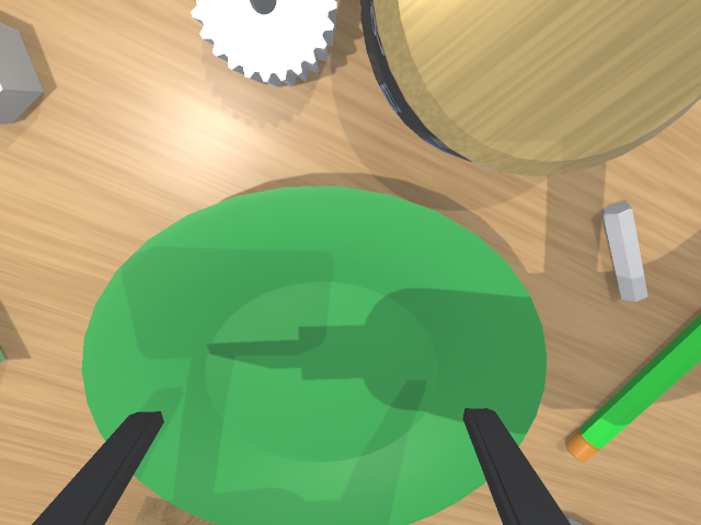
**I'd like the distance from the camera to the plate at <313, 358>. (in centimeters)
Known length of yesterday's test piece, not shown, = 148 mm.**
13.7 cm

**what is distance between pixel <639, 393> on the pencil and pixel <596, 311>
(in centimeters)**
4.5 cm

